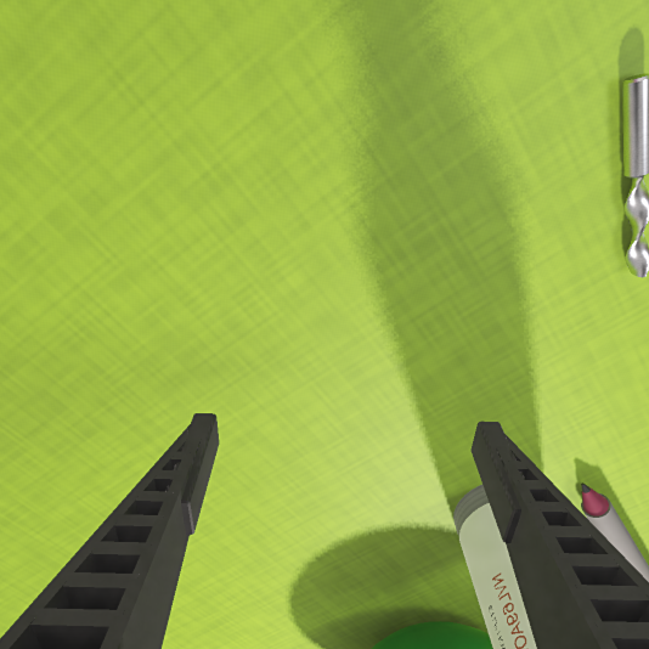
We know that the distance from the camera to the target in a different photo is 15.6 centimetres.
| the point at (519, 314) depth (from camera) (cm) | 25.6 |
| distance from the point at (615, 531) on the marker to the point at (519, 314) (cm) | 17.5 |
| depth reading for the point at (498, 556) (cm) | 27.4 |
